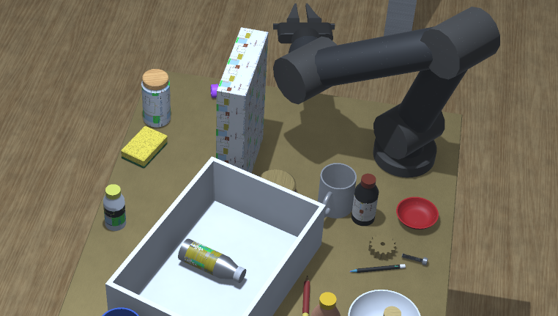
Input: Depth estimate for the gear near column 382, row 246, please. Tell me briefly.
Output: 2.35 m or so.
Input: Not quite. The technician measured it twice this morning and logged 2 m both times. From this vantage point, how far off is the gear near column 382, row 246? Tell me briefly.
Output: The camera is 2 m from the gear near column 382, row 246.
